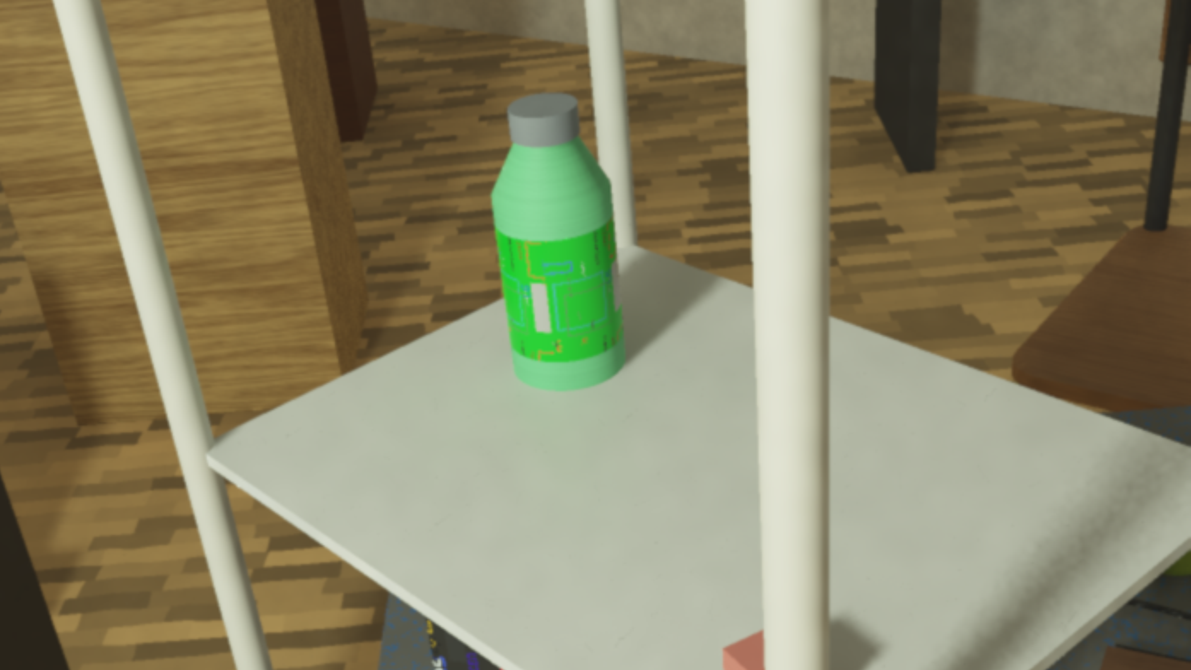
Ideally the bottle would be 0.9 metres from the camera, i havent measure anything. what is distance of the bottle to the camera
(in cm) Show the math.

Physical span ~ 5.1 cm
Endpoints: (498, 247), (614, 236)
Span in the image = sqrt((614 - 498)**2 + (247 - 236)**2) = 117 px
Focal length ~ 1530 px
Depth = focal length * physical span / span in the image = 1530 * 5.1 / 117 = 66.7 cm
